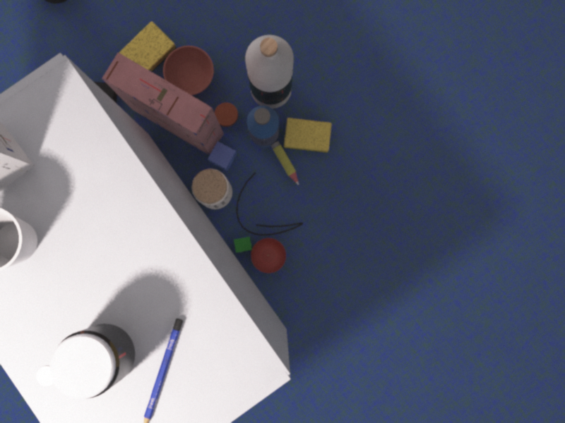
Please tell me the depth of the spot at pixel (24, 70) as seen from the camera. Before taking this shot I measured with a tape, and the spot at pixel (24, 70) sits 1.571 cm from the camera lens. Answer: I think there's been a mix-up: it looks like 1.571 metres, not 1.571 cm.
